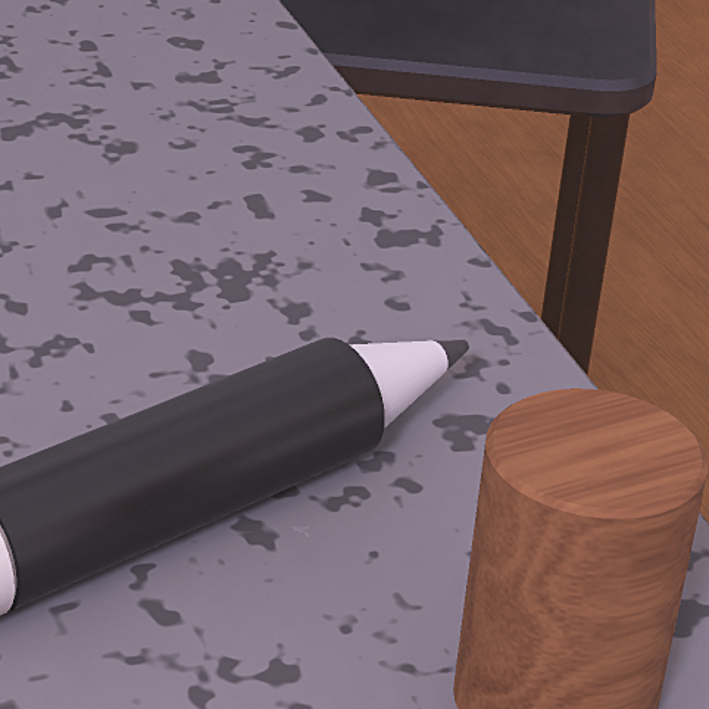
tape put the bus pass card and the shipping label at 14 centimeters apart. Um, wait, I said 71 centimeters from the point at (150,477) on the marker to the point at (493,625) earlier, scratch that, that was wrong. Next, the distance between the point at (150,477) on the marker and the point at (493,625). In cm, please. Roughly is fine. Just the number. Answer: 5
